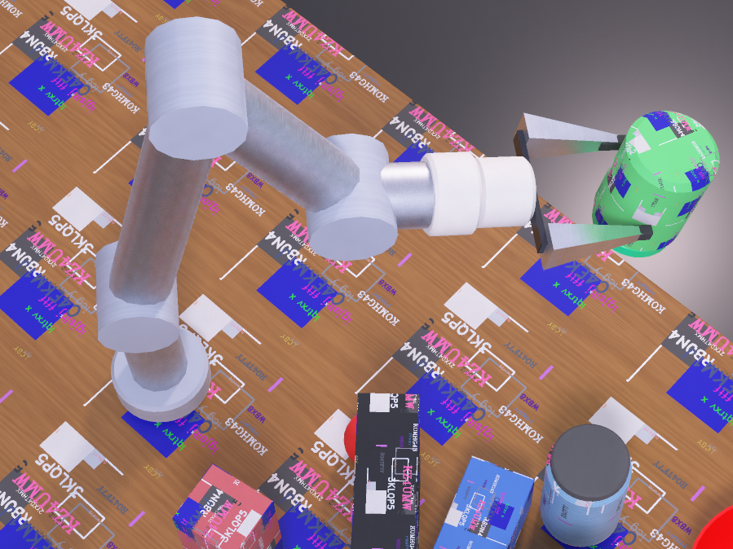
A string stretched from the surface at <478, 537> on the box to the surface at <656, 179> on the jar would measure 0.4 meters.
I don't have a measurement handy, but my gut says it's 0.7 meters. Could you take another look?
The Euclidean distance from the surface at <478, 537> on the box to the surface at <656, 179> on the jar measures 0.4 meters.
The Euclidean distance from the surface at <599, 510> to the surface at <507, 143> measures 1.2 meters.
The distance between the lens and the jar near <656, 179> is 1.6 meters.
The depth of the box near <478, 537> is 1.7 meters.
